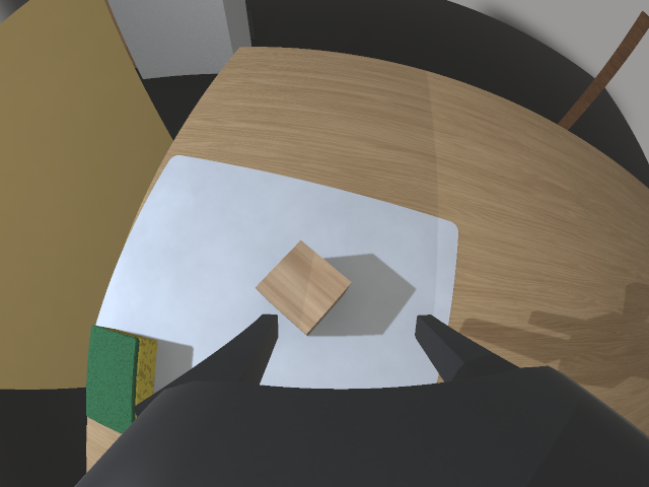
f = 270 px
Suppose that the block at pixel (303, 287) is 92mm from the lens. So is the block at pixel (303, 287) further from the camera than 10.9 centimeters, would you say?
Nope
